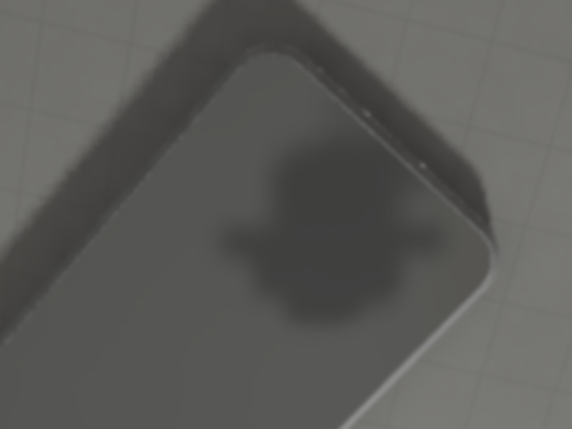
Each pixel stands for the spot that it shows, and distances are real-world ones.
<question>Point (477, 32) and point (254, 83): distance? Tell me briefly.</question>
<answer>About 46 millimetres apart.</answer>
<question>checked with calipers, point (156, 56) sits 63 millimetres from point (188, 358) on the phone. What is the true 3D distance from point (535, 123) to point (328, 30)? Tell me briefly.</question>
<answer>47 millimetres</answer>
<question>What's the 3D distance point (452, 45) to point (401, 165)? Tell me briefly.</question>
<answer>Straight line: 27 millimetres.</answer>
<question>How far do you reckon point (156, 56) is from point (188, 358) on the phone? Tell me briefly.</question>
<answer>You said it's 63 millimetres.</answer>
